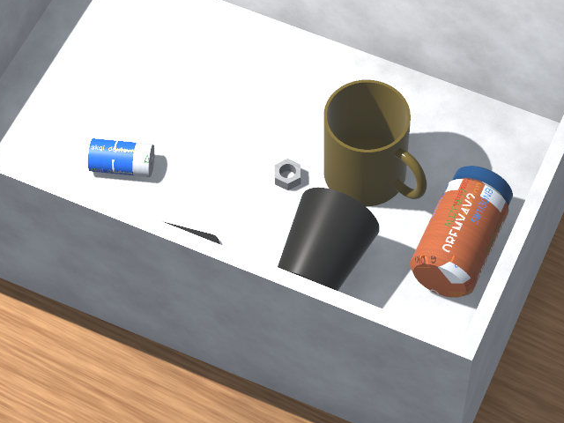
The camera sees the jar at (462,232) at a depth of 1.63m.
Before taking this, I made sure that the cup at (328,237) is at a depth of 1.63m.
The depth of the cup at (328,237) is 1.63m.
